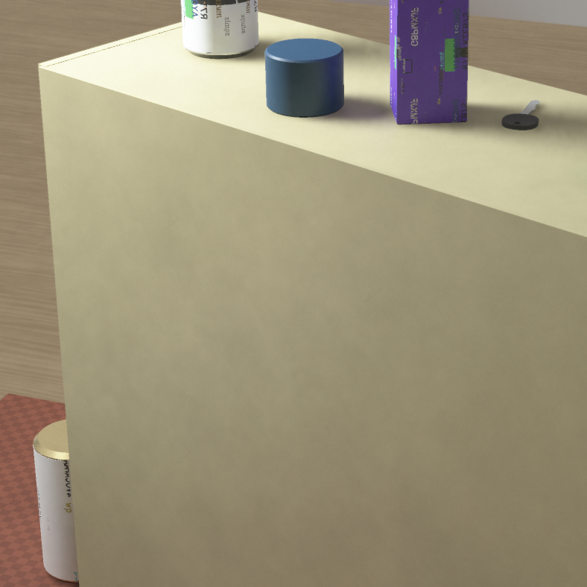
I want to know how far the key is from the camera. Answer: About 1193 mm
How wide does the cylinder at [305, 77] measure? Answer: About 49 mm
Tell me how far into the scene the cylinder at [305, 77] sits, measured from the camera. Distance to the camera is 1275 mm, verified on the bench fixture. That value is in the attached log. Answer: 1275 mm
